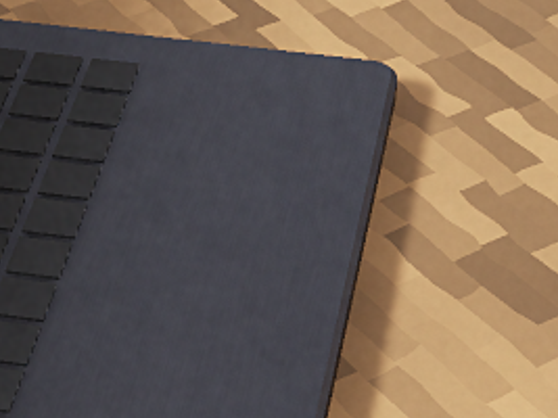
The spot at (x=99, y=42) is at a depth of 772mm.
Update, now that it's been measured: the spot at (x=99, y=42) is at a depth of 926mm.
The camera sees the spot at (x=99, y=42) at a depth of 926mm.
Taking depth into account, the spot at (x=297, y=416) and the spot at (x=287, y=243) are 89mm apart.
